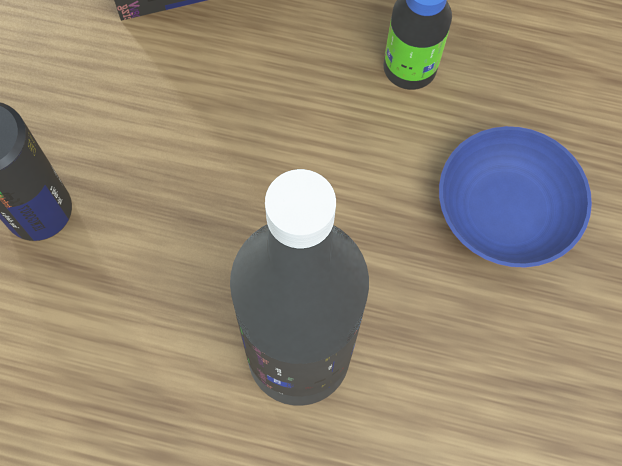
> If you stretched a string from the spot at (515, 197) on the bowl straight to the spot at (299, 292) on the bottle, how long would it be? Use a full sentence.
The straight-line distance between the spot at (515, 197) on the bowl and the spot at (299, 292) on the bottle is 31.8 centimetres.
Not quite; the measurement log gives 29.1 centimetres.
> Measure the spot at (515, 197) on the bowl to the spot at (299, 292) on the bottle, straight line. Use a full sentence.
The spot at (515, 197) on the bowl and the spot at (299, 292) on the bottle are 29.1 centimetres apart.
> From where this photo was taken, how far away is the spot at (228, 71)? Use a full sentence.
Seen from the camera, the spot at (228, 71) lies at a depth of 67.7 centimetres.
